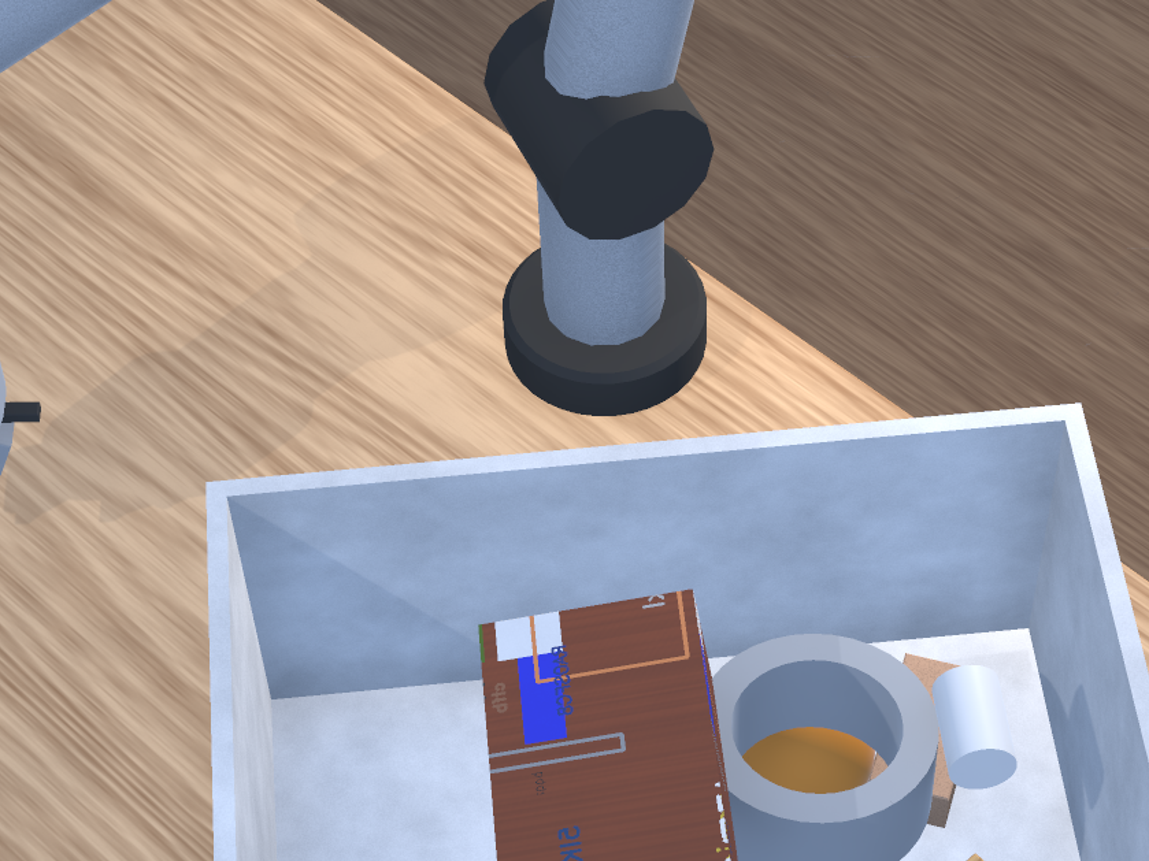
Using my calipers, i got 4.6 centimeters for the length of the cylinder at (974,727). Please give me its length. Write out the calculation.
Physical size ≈ 4.6 cm (your figure)
There's nothing to calculate: the length is 4.6 cm.
